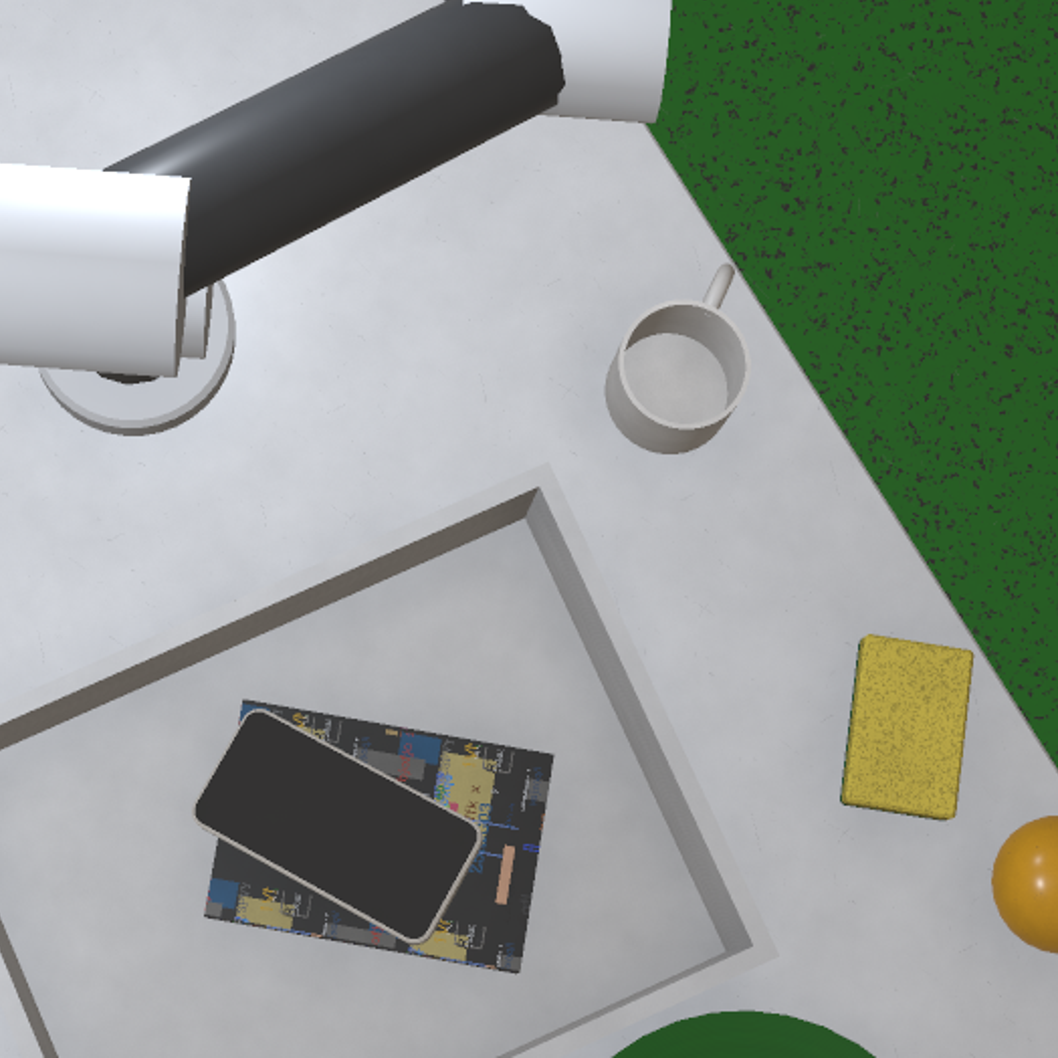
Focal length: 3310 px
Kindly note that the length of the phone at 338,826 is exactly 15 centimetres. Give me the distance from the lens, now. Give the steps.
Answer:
Real size = 15.0 cm (your figure)
Edge pixels: (218, 759), (455, 890)
Apparent size = √((455 - 218)² + (890 - 759)²) = 271 px
Depth = focal length · real size / apparent size = 3310 · 15.0 / 271 = 183.2 cm
